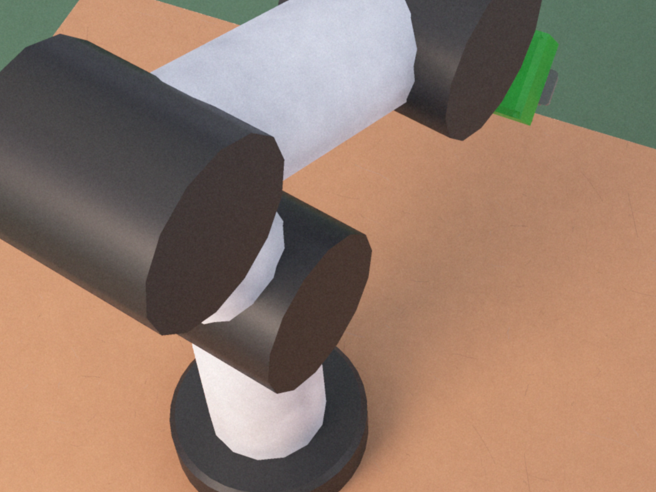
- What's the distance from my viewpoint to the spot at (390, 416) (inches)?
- roughly 37.6 inches
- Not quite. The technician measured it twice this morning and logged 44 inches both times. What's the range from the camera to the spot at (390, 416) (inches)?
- 44 inches
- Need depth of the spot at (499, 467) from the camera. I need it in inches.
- roughly 42.8 inches
